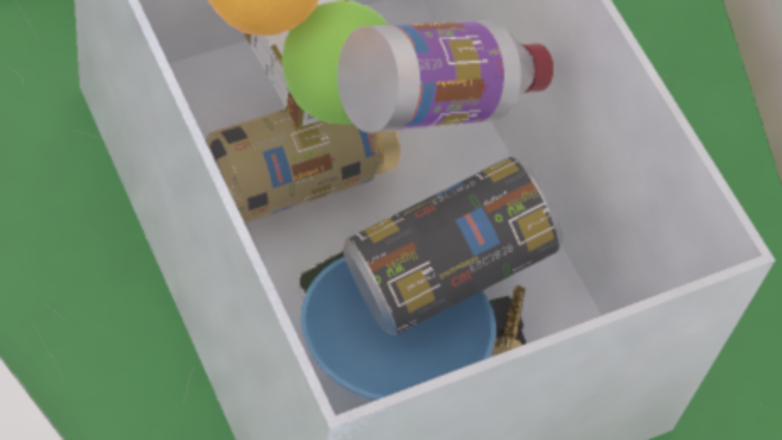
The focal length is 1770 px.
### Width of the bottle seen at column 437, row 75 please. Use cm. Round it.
6

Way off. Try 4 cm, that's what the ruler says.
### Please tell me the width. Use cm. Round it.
4

